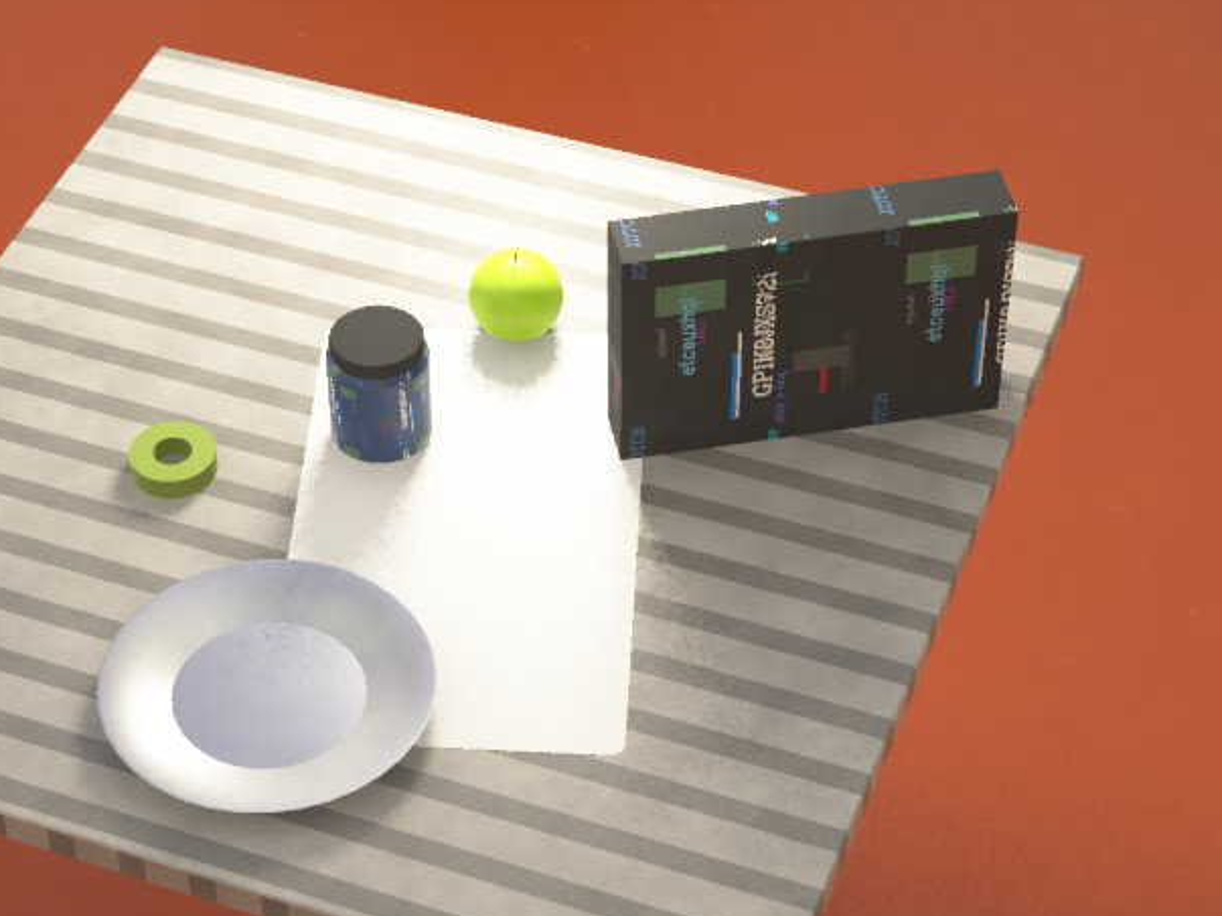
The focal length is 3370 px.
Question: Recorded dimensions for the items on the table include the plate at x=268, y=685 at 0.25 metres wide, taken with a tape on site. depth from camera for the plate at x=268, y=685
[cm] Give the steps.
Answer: Actual span = 25.0 cm (from the question)
Endpoints: (98, 685), (436, 685)
Apparent span = 436 - 98 = 338 px
Distance from the camera = focal length * actual span / apparent span = 3370 * 25.0 / 338 = 249.3 cm
